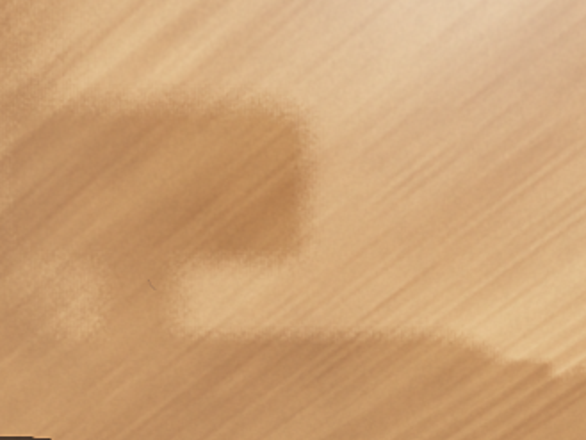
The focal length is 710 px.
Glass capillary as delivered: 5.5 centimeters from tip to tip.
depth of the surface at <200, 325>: 15 centimeters
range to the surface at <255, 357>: 16 centimeters
